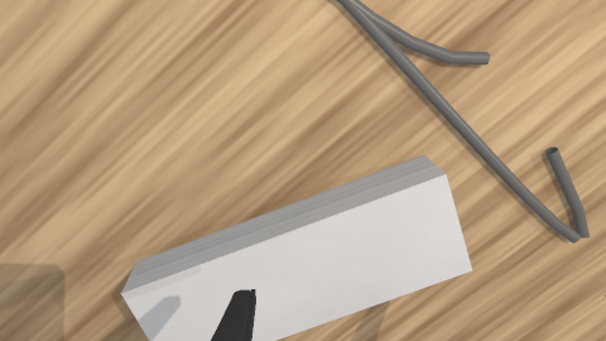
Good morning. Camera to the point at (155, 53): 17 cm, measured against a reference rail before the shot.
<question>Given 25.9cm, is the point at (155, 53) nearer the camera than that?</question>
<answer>Yes.</answer>
